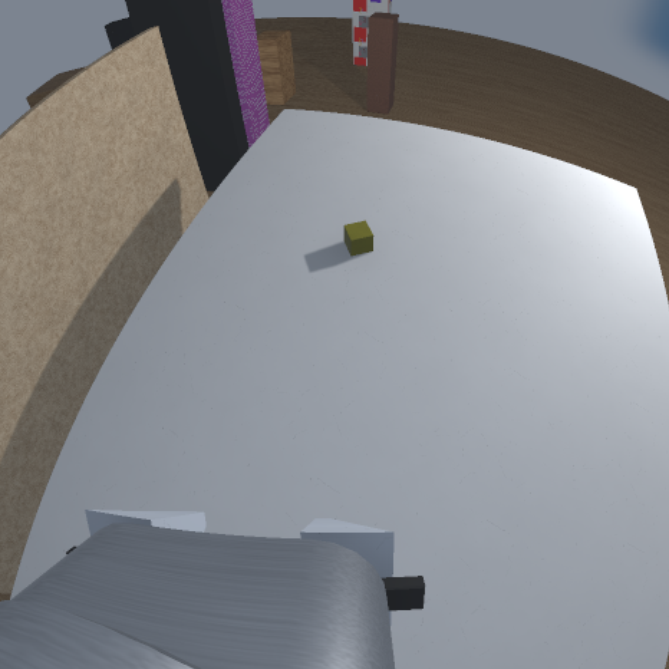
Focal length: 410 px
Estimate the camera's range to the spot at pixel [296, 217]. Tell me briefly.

Estimated at 21.2 in.

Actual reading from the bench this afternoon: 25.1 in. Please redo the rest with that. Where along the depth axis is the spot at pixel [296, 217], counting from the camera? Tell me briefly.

25.1 in.

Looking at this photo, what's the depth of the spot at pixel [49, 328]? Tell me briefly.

Depth: 28.1 in.

